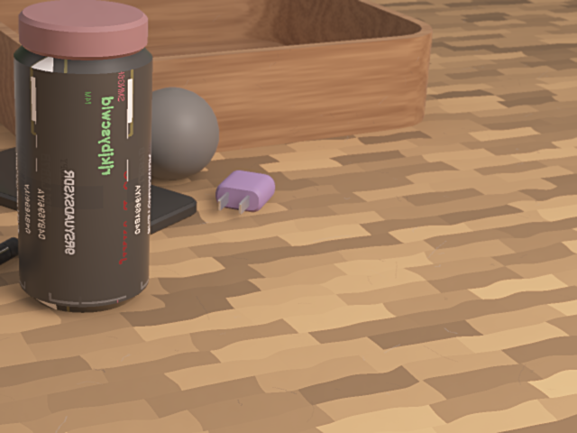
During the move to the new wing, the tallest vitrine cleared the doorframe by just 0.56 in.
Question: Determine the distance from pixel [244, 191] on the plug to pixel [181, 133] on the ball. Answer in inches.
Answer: Straight line: 2.1 in.

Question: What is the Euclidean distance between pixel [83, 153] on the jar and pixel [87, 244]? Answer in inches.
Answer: 1.8 in

